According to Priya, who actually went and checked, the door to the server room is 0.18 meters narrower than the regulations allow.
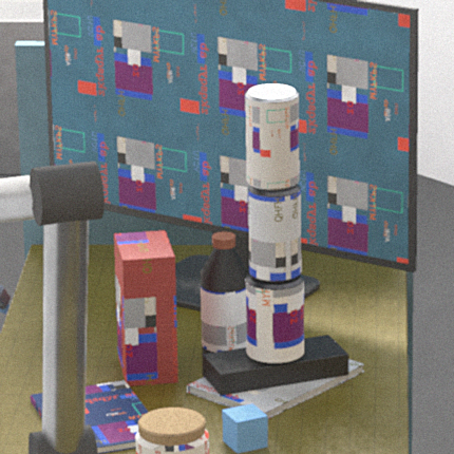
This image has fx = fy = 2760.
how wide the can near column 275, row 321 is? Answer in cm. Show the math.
Distance from the camera ≈ 352.1 cm
Opposite edges: (246, 319), (303, 319)
Apparent span = 303 - 246 = 57 px
True span = distance from the camera × apparent span / focal length = 352.1 × 57 / 2760 = 7.3 cm
